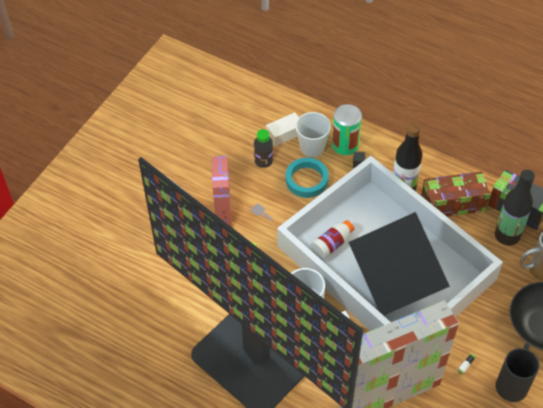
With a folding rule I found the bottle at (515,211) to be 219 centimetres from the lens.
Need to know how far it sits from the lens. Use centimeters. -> 219 centimetres
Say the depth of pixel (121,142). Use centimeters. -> 248 centimetres
